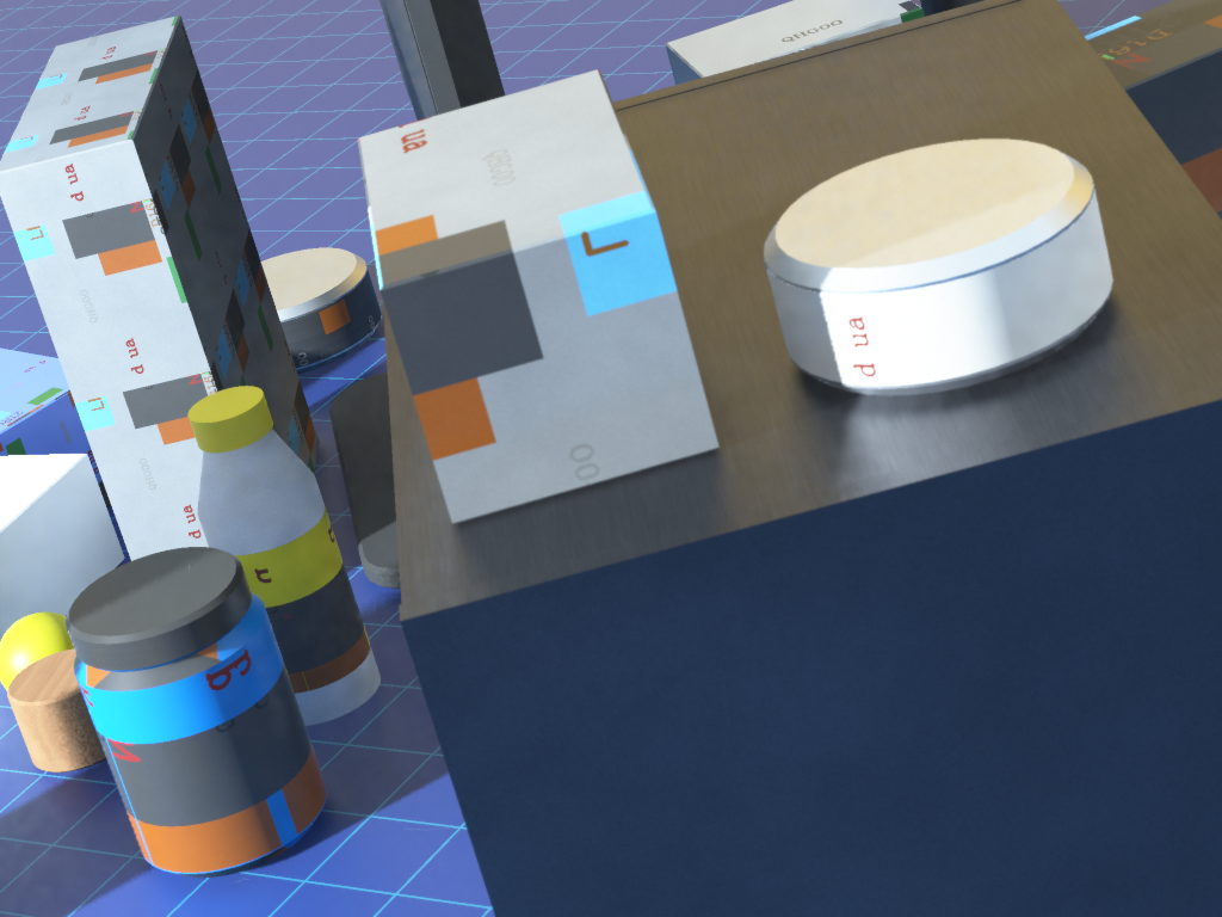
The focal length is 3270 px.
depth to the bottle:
49.3 inches
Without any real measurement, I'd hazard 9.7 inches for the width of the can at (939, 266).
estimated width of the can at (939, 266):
3.3 inches
